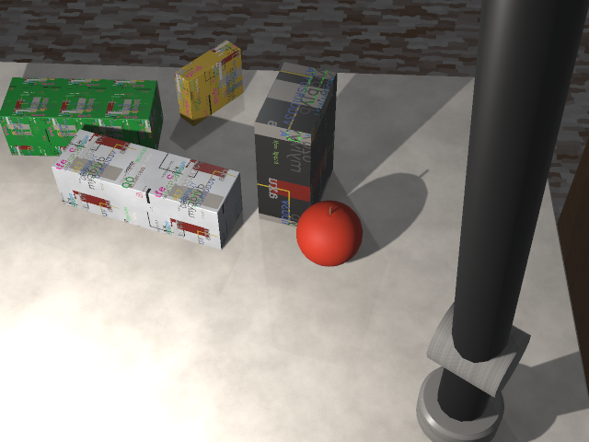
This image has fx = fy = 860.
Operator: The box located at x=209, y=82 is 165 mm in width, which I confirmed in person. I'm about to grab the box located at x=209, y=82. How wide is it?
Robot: 165 mm
